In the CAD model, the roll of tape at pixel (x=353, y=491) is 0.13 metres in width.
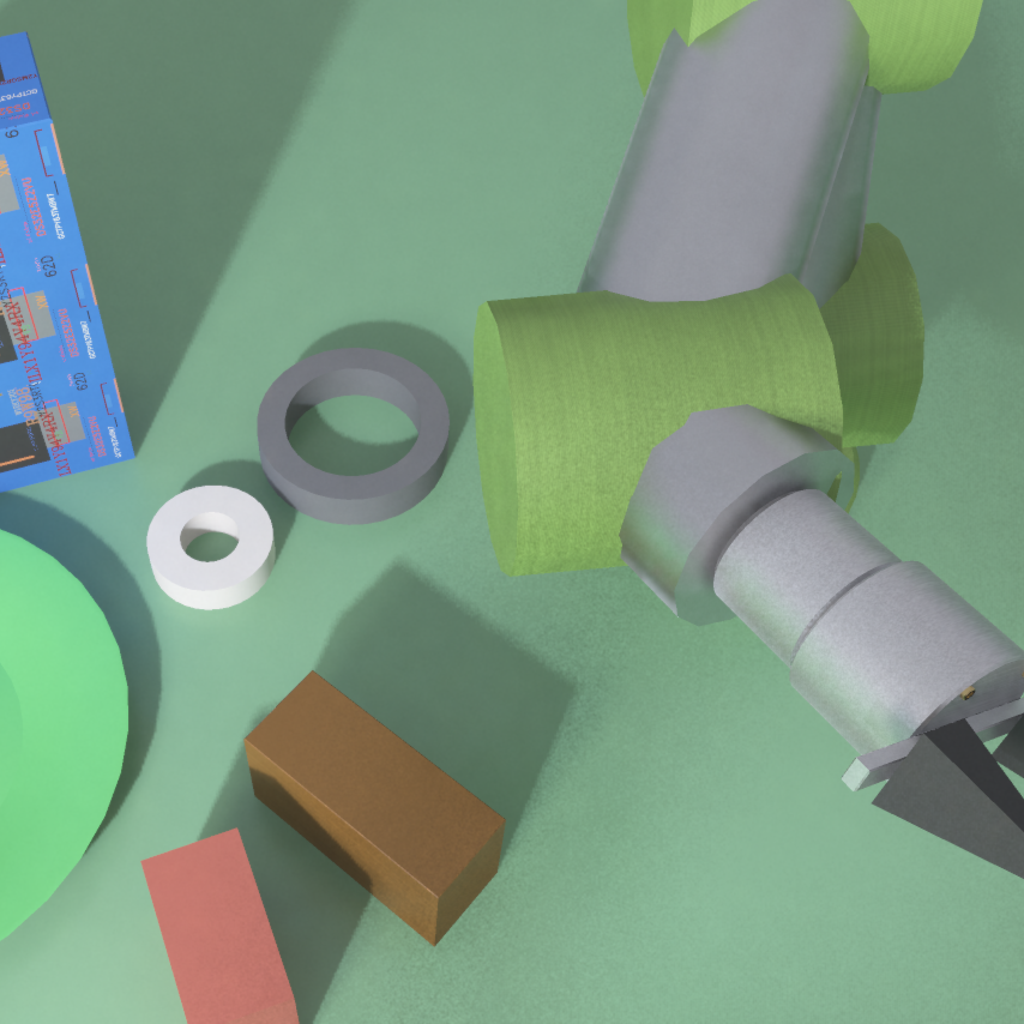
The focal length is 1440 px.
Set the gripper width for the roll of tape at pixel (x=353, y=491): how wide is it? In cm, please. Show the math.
Physical size = 13.0 cm (given)
So the width is 13.0 cm.
